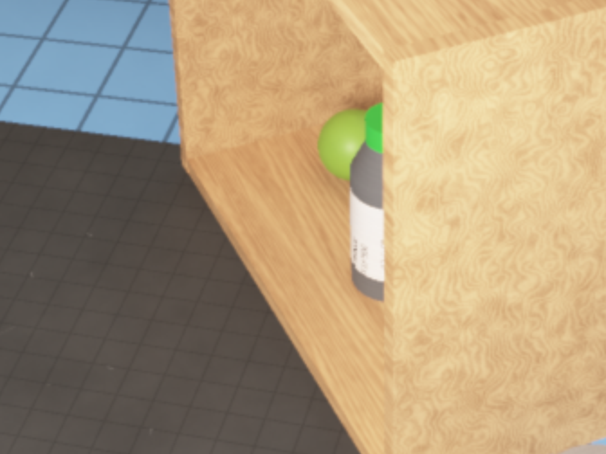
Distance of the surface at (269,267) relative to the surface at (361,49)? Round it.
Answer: 0.17 meters
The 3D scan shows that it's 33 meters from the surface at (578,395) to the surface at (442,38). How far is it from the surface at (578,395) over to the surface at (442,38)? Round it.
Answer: About 0.24 meters, going by the photo. Is 33 meters a typo?
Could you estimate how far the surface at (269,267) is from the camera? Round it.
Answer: 1.09 meters
